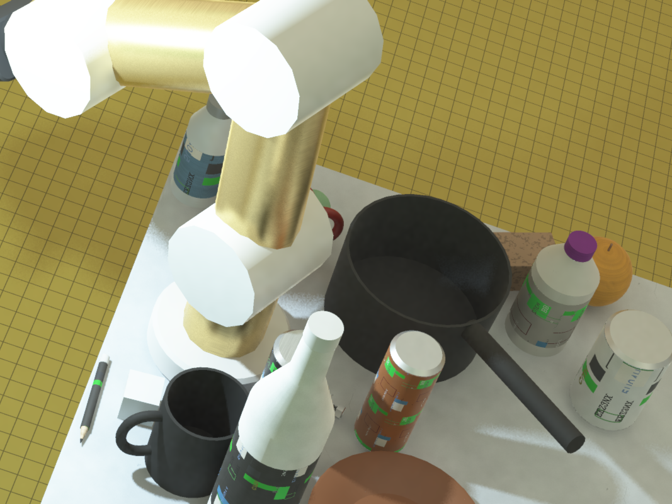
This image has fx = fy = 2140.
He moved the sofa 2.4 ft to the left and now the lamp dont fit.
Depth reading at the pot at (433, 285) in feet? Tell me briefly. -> 7.2 ft or so.
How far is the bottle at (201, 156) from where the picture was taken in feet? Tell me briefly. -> Close to 7 ft.
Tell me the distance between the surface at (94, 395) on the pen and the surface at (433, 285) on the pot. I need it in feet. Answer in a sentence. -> The distance is about 1.3 ft.
